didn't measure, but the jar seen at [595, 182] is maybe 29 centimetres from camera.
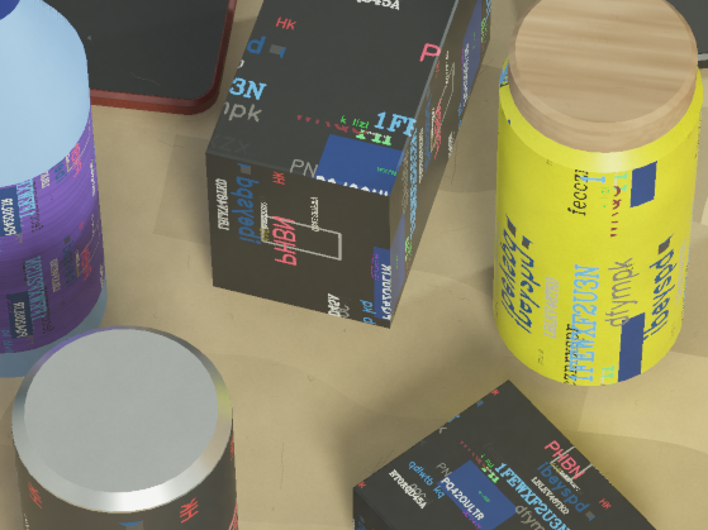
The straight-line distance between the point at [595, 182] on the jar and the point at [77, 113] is 16 centimetres.
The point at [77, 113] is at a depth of 150 centimetres.
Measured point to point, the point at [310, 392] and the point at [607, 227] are 14 centimetres apart.
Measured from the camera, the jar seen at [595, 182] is 148 centimetres away.
